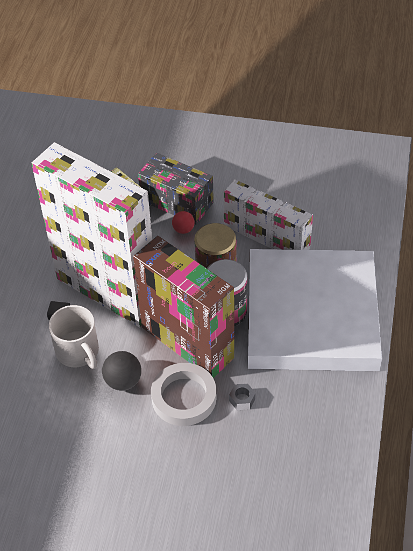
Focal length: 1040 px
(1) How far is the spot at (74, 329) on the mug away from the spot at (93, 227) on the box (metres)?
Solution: about 0.23 metres
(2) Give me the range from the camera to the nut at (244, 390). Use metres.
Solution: about 1.75 metres
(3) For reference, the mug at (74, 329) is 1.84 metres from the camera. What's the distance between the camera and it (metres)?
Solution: 1.84 metres
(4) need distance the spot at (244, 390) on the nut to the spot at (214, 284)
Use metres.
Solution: about 0.21 metres
